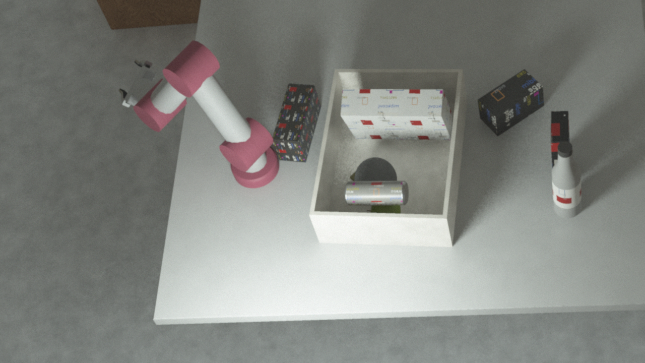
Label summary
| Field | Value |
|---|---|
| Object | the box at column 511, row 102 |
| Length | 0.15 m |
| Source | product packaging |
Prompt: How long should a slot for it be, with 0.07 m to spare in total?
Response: 0.22 m.

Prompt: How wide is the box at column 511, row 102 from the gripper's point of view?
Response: 0.09 m.

